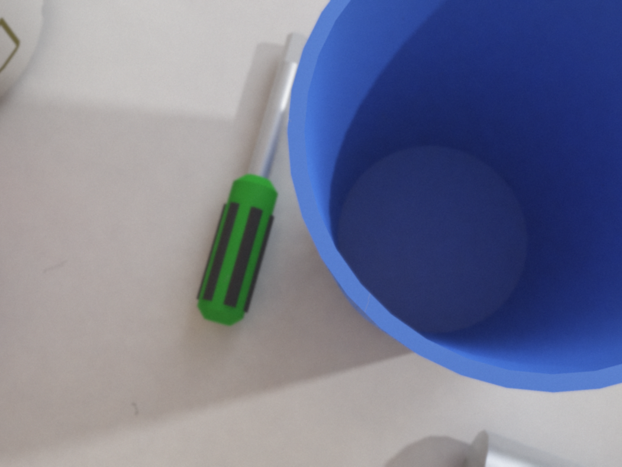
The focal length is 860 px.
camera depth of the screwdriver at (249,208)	25 centimeters
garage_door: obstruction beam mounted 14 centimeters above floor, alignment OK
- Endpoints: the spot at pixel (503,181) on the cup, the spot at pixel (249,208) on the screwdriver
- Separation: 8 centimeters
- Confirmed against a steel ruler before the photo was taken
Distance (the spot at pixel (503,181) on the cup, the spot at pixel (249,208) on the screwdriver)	8 centimeters
